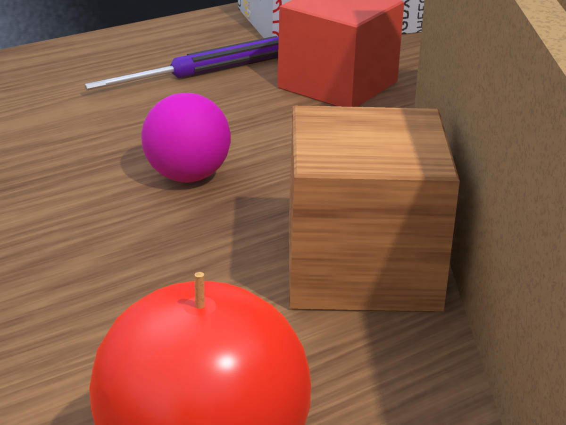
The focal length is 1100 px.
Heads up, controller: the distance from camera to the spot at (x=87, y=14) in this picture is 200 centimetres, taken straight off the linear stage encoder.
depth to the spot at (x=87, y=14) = 200 centimetres
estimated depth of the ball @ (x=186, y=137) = 37.8 centimetres
